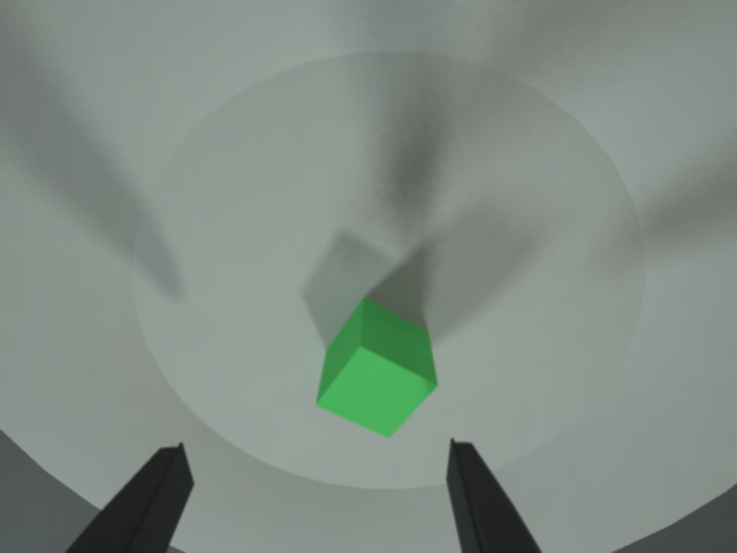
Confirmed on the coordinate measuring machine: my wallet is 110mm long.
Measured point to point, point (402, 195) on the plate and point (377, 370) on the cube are 46mm apart.
